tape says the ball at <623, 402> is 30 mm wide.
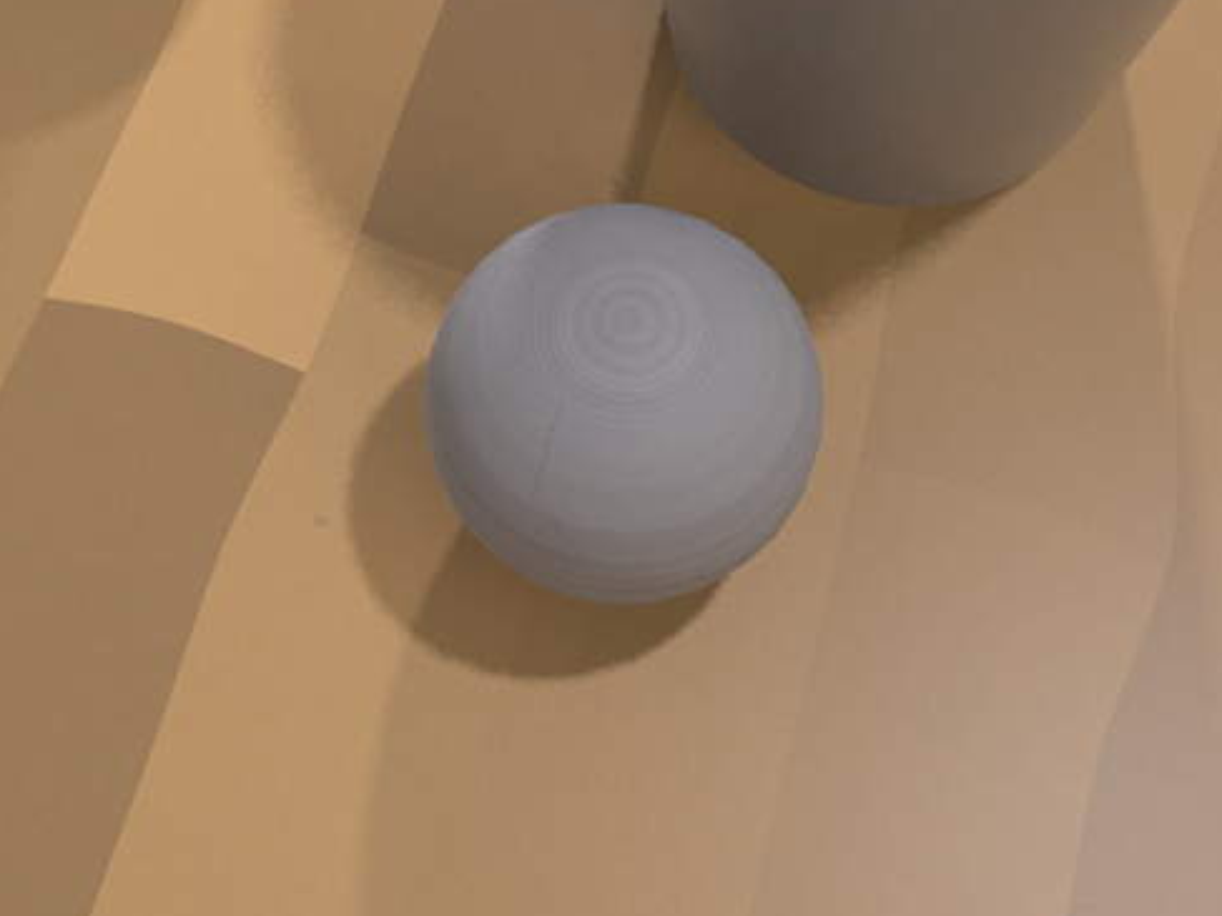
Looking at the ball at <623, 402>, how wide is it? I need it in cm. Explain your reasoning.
True size = 3.0 cm (as stated)
No estimate is needed, so the answer is 3.0 cm.
